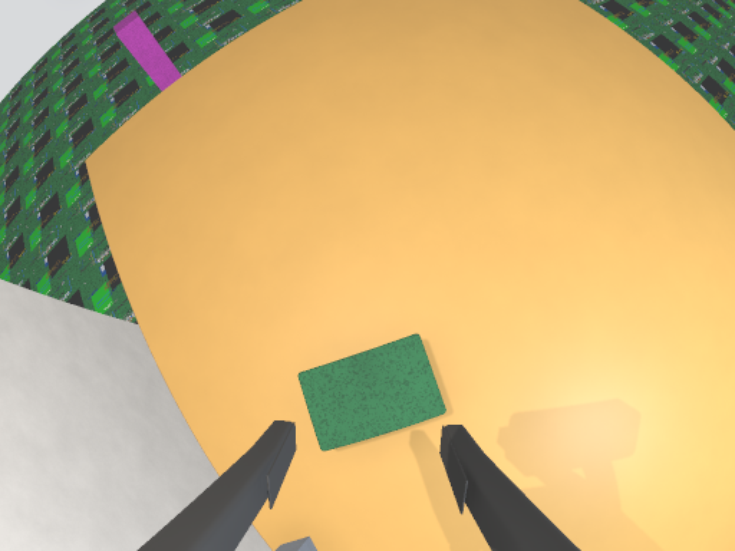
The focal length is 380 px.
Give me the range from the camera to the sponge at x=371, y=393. 29.9 centimeters
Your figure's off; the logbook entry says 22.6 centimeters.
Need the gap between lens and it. 22.6 centimeters
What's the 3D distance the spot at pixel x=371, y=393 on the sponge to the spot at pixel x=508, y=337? 10.5 centimeters
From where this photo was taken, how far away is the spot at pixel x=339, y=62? 34.8 centimeters
